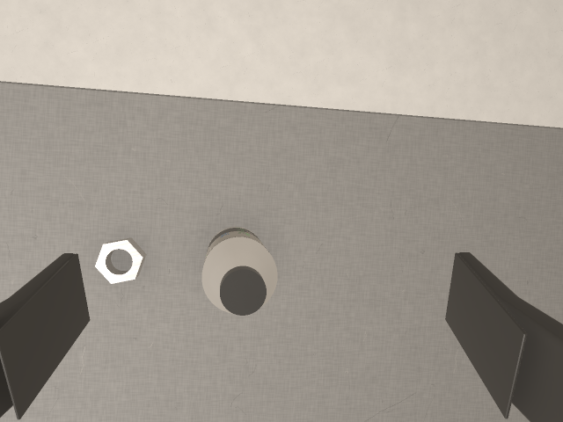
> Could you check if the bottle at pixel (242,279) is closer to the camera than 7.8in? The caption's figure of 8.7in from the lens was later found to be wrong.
No.
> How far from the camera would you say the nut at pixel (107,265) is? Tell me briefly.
It's 16.5in away.
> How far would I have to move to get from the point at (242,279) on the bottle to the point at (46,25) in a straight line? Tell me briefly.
It's about 49.9in.
